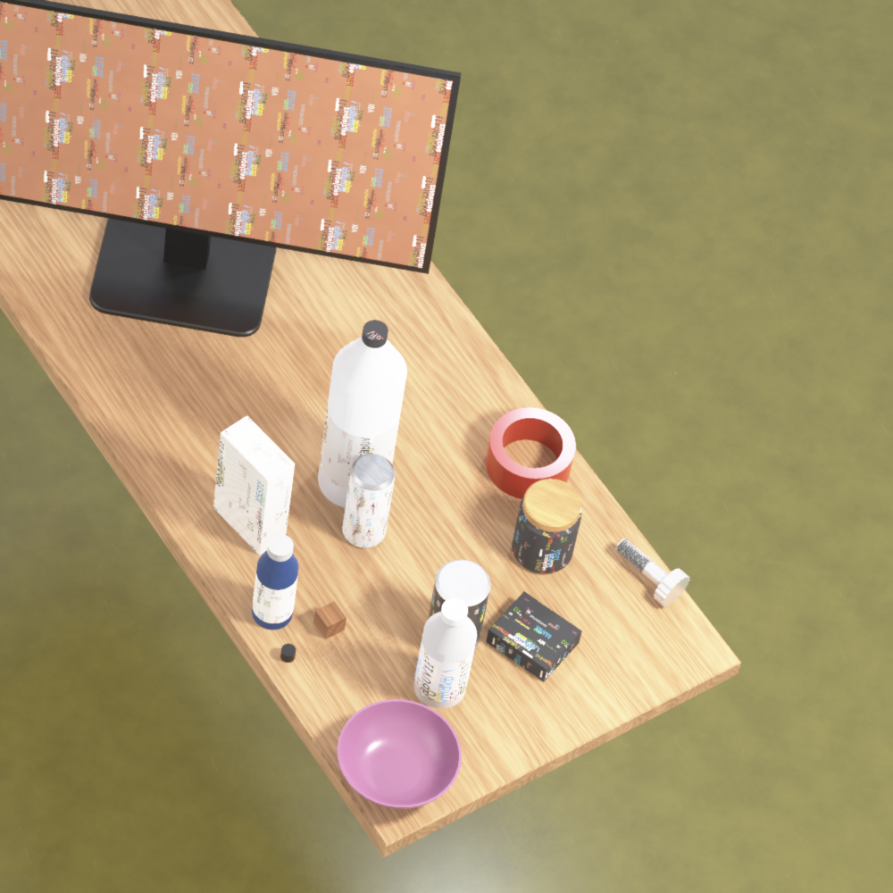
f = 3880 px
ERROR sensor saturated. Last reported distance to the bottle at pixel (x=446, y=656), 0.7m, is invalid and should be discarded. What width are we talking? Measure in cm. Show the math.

Depth ~ 454.2 cm
Opposite edges: (420, 648), (471, 658)
Apparent size = sqrt((471 - 420)**2 + (658 - 648)**2) = 52 px
Physical size = depth * apparent size / focal length = 454.2 * 52 / 3880 = 6.1 cm
